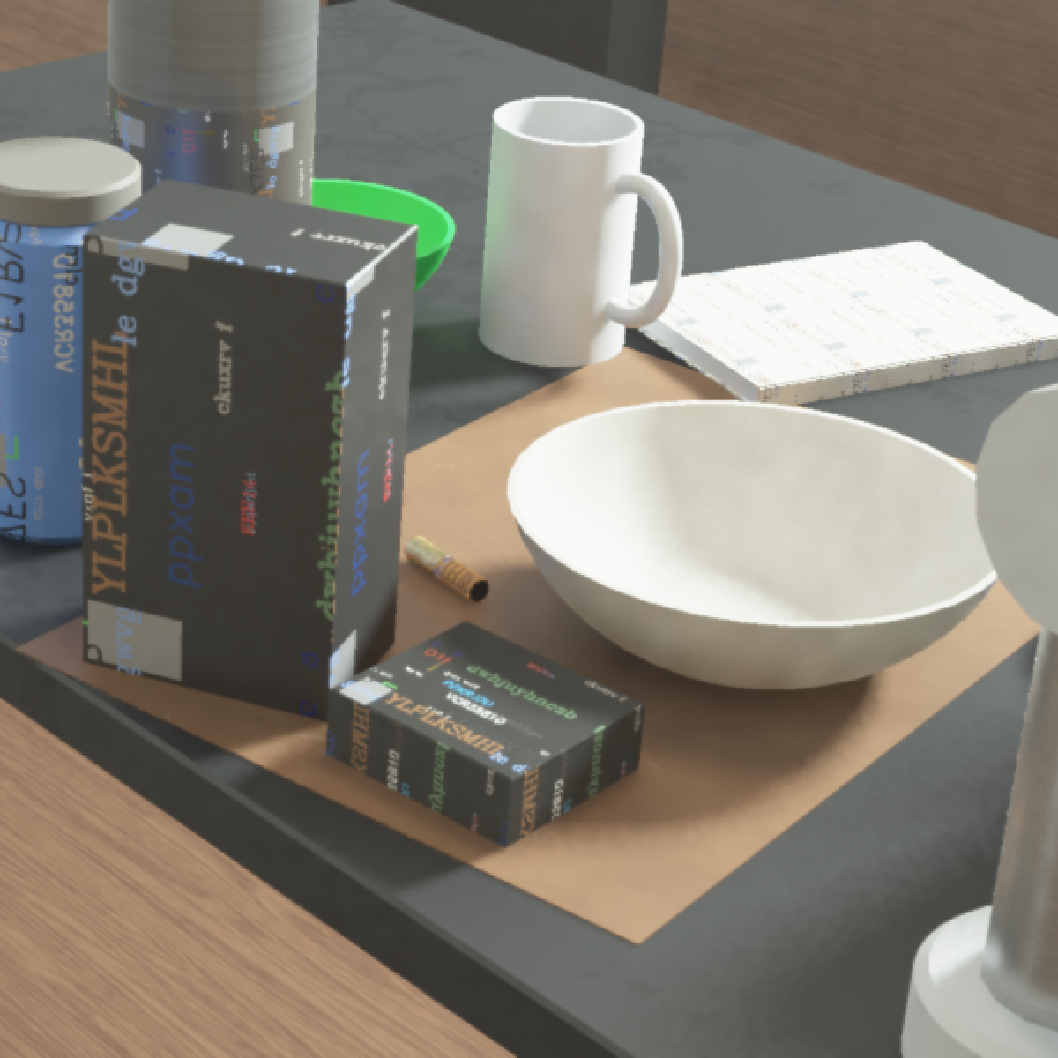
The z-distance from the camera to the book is 1334 mm.
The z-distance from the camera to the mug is 1271 mm.
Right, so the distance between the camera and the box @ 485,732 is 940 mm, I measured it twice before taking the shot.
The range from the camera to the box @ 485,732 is 940 mm.
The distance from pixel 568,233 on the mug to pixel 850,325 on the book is 158 mm.
